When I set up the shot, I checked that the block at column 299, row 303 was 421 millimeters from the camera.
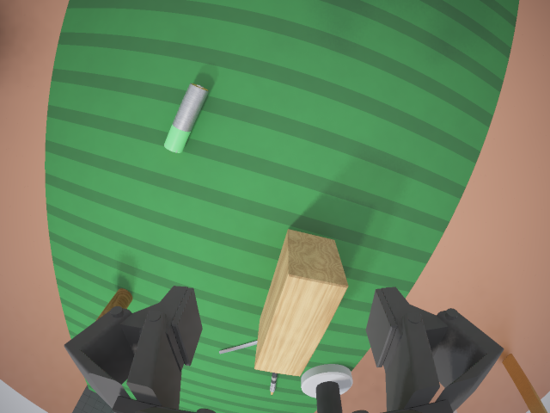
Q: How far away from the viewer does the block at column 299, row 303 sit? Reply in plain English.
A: That's 421 millimeters.
